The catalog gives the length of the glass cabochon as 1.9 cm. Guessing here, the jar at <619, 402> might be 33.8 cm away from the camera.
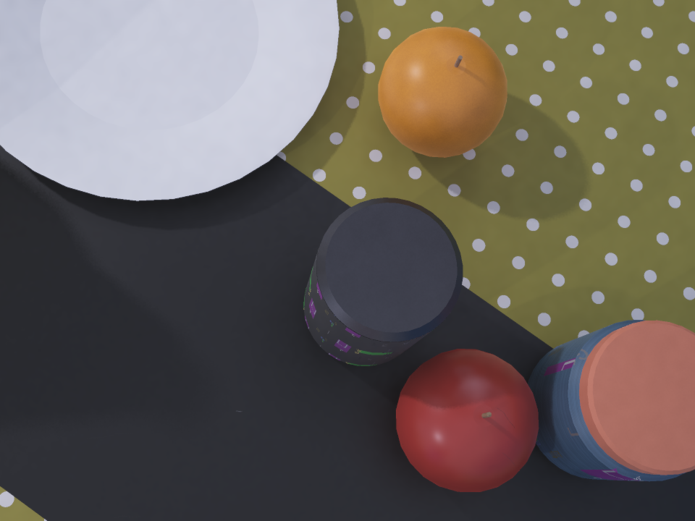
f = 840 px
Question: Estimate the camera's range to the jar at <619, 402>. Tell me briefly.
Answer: The camera sees the jar at <619, 402> at a depth of 42.4 cm.

